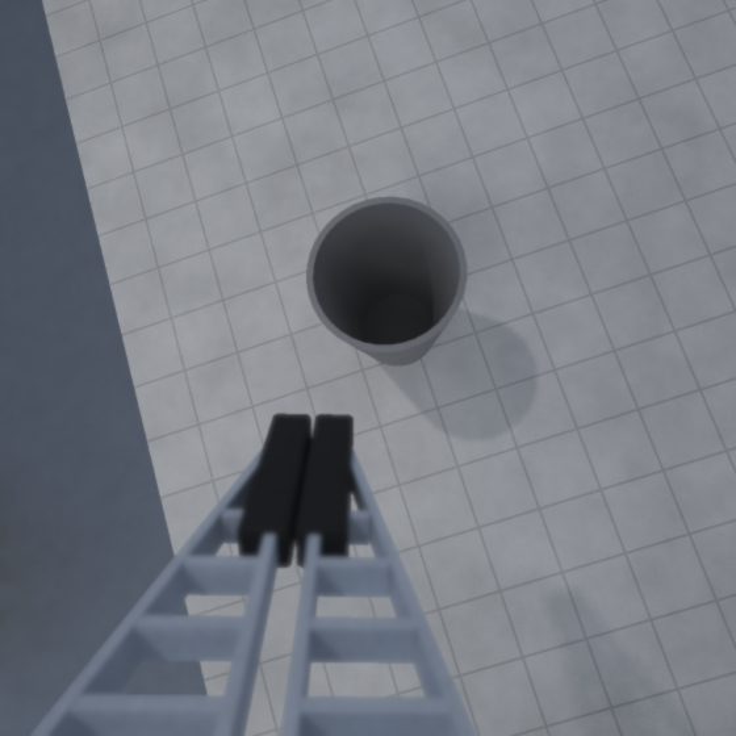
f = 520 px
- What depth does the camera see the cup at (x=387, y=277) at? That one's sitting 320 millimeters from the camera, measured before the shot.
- It's 320 millimeters.
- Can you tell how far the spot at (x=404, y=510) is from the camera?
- That's 331 millimeters.
